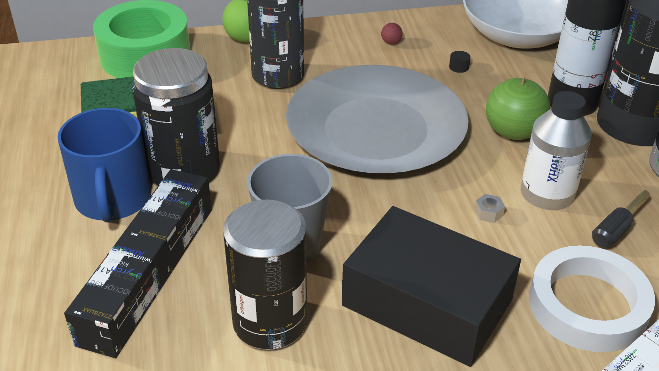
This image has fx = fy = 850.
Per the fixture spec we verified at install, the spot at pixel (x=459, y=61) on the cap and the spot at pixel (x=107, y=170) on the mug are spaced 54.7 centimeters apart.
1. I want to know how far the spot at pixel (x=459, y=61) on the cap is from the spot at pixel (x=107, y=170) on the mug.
54.7 centimeters.
